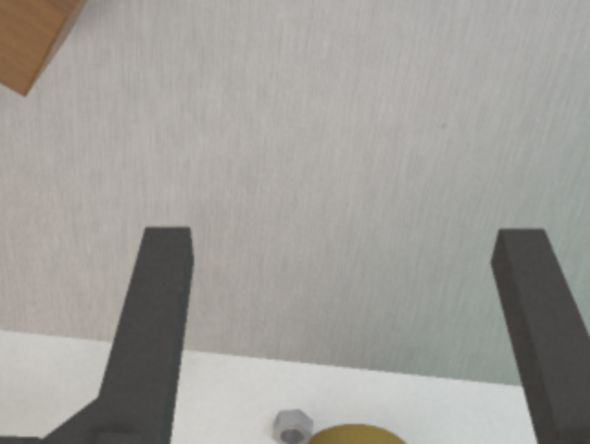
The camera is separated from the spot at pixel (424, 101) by 26.4cm.
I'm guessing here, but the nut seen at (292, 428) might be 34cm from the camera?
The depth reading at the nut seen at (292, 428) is 35.2cm.
